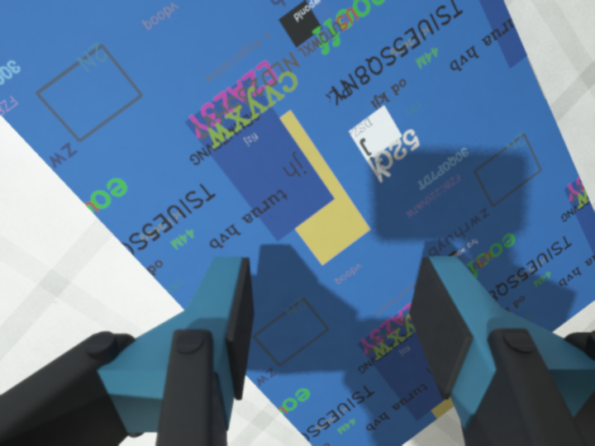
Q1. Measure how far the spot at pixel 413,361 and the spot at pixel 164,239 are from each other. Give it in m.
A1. 0.1 m

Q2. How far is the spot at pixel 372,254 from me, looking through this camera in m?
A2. 0.115 m

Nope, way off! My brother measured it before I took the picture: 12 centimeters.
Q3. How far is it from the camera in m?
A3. 0.12 m

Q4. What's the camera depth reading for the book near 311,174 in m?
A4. 0.11 m

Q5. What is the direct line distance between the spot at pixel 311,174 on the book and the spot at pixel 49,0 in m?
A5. 0.086 m

